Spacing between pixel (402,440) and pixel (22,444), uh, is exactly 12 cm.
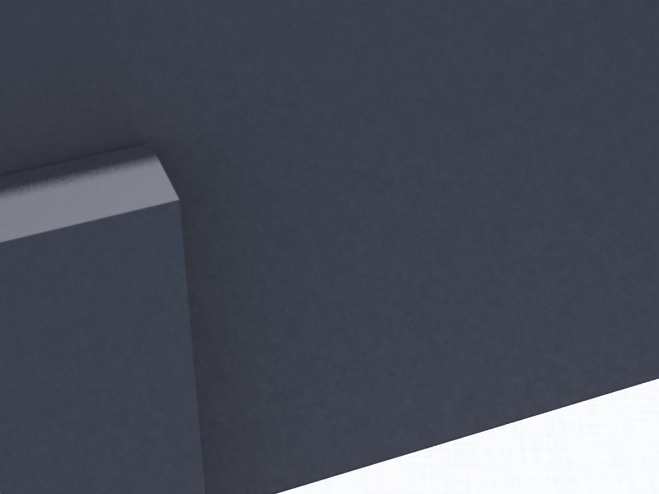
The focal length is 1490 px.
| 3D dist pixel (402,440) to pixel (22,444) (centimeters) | 12 |
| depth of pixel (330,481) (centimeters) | 55 |
